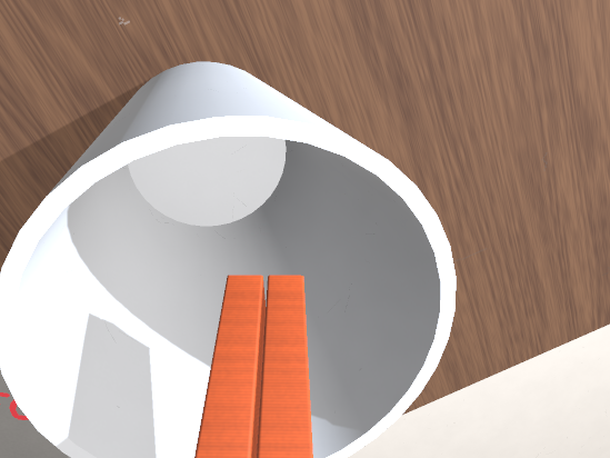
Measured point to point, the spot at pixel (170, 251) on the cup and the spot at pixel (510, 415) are 142.9 centimetres apart.
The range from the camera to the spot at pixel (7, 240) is 18.8 centimetres.
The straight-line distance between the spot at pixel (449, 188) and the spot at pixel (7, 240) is 15.3 centimetres.
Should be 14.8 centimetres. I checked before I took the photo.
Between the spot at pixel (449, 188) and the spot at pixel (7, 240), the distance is 14.8 centimetres.
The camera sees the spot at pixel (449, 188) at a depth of 20.6 centimetres.
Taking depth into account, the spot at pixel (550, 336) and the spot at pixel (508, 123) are 10.2 centimetres apart.
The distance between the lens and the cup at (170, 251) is 17.1 centimetres.
